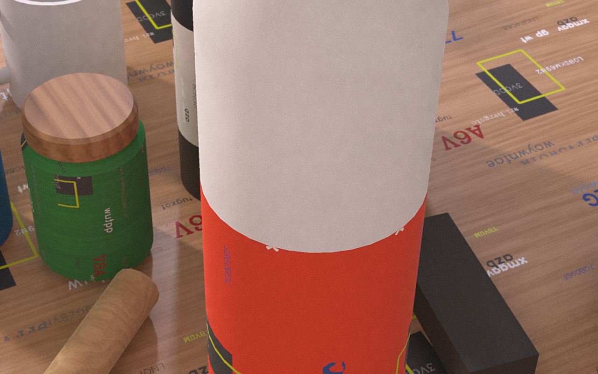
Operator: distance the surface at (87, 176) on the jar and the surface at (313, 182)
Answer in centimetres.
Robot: Looks like 19.9 centimetres.
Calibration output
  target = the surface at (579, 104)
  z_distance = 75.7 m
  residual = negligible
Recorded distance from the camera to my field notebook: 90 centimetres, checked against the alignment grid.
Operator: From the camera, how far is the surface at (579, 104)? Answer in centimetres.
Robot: I think there's been a mix-up: it looks like 75.7 centimetres, not 75.7 m.
